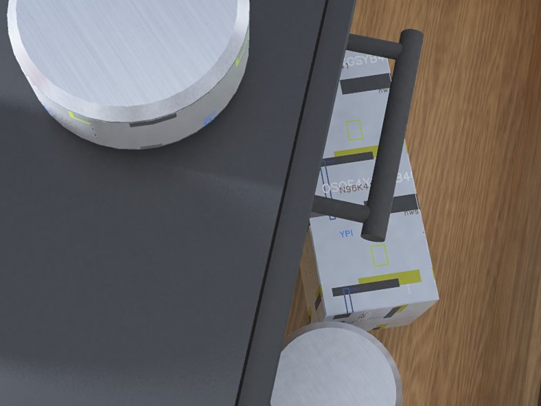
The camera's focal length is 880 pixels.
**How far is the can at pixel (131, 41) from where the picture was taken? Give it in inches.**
11.8 in.

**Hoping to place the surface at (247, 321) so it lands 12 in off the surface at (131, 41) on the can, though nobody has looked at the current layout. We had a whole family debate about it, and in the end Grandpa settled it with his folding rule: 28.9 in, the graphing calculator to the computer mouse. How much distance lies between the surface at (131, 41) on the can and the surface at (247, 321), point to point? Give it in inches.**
4.1 in.

